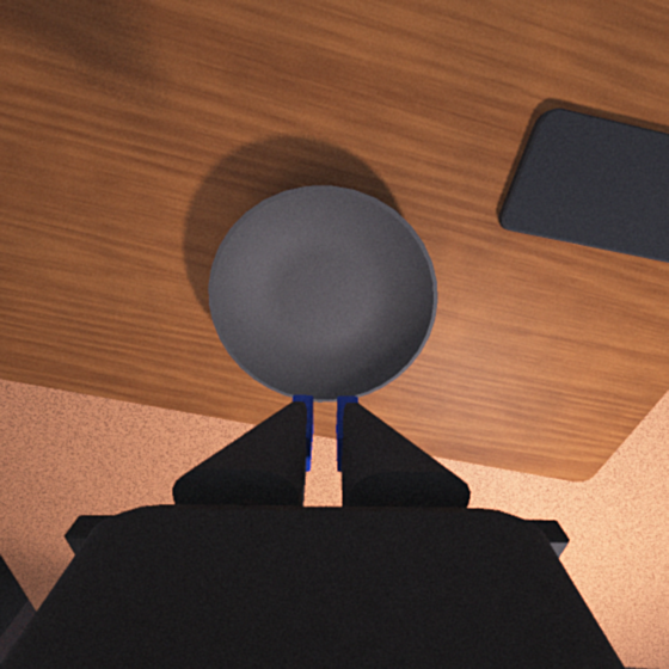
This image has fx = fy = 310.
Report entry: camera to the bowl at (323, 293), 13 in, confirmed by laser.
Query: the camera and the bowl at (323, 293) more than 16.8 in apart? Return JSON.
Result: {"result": false}
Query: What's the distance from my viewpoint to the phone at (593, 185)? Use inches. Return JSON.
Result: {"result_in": 11}
